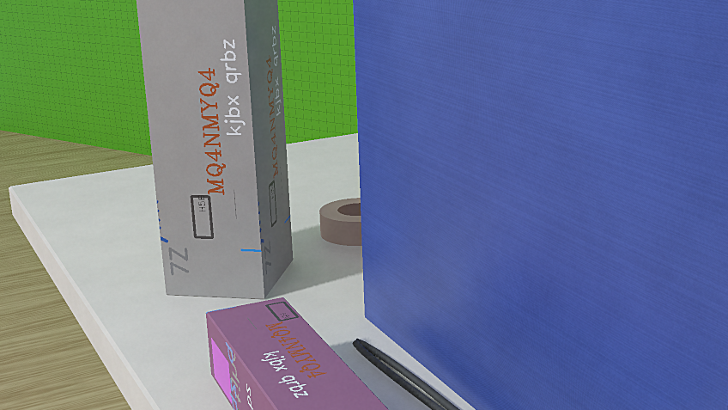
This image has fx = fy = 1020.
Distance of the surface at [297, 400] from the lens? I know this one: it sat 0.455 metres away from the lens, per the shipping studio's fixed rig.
0.455 metres
